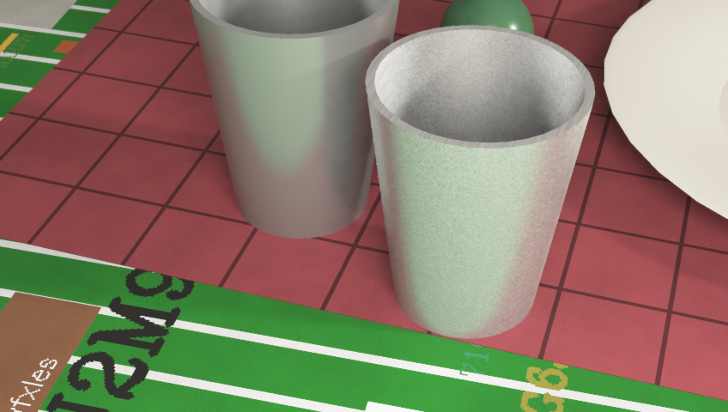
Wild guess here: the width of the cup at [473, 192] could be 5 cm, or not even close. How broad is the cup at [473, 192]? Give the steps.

Distance ≈ 38.9 cm
Edge pixels: (374, 150), (561, 207)
Span in pixels = √((561 - 374)² + (207 - 150)²) = 195 px
Focal length ≈ 1200 px
Physical span = distance × span in pixels / focal length = 38.9 × 195 / 1200 = 6.3 cm
